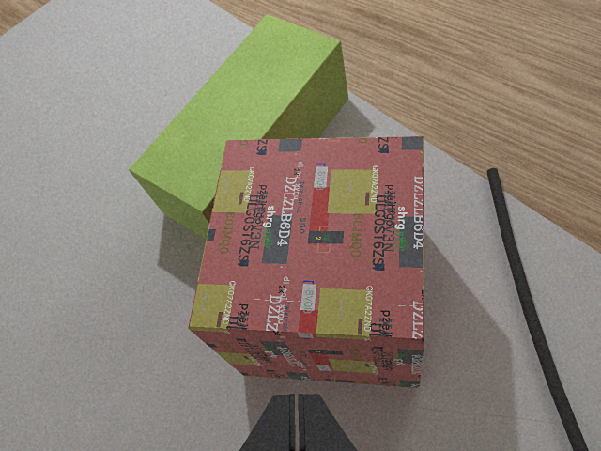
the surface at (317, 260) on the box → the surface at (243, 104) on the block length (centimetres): 14
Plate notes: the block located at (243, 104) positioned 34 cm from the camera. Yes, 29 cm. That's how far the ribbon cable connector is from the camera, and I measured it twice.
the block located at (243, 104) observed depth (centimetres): 34
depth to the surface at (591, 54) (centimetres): 38
